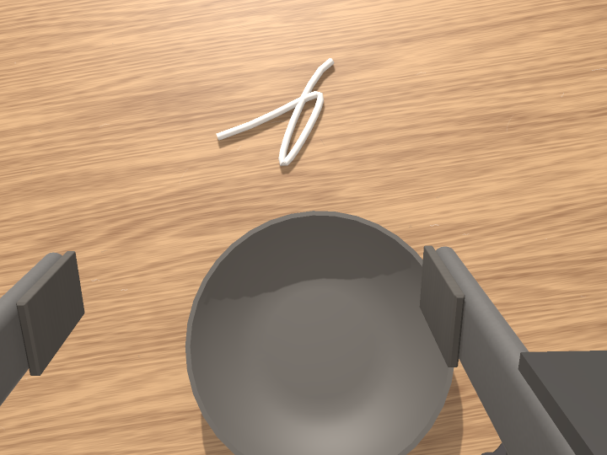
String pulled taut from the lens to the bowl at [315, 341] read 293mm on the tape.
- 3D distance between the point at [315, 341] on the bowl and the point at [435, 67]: 174mm.
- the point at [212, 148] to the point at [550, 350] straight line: 213mm.
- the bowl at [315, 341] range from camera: 293mm.
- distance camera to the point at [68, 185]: 323mm.
